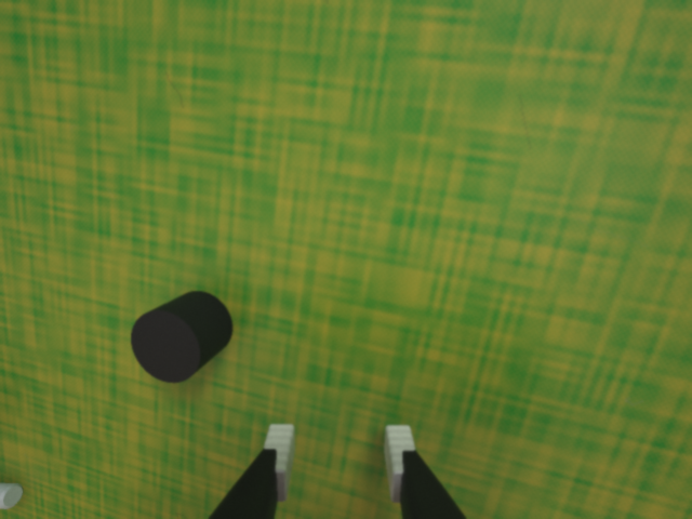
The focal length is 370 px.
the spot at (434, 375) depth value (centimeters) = 11.3
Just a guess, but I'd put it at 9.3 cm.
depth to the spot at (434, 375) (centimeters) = 11.3
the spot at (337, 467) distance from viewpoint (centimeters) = 12.8
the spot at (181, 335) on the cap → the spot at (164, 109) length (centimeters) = 6.9
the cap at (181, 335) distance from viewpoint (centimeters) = 10.6
